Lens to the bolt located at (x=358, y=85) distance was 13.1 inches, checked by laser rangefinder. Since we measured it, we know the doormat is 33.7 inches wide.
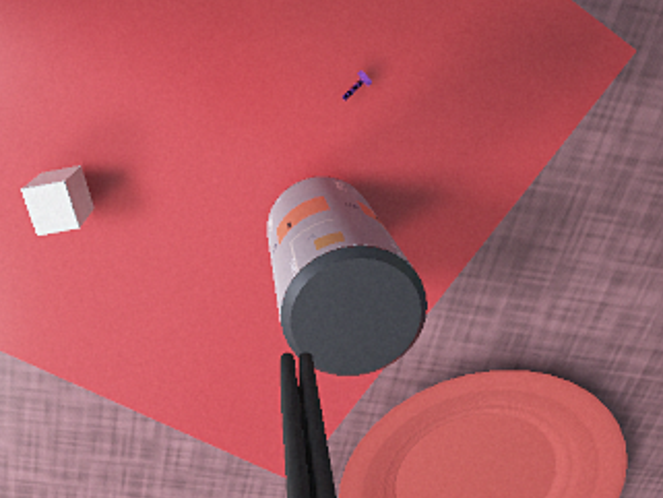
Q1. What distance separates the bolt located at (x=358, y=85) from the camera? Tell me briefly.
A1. 13.1 inches.

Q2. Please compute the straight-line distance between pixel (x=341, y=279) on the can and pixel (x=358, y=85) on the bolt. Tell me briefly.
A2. 5.4 inches

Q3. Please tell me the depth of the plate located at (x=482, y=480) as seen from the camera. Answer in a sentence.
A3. The camera is 18.4 inches from the plate located at (x=482, y=480).

